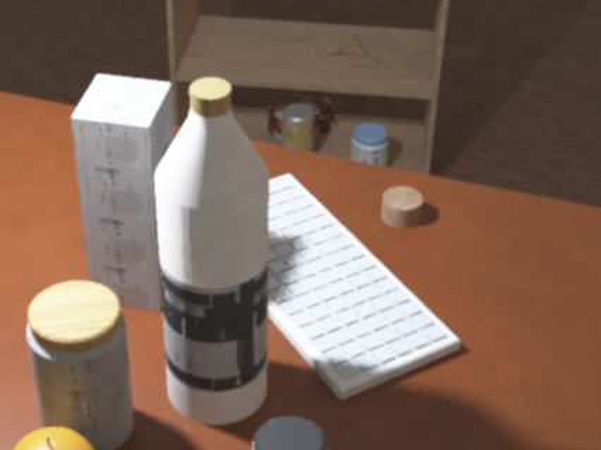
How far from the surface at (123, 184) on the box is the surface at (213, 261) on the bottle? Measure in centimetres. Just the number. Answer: 17.5
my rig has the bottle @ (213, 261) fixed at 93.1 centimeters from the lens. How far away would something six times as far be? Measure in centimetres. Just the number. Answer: 558.6
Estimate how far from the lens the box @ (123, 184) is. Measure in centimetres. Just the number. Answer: 106.7
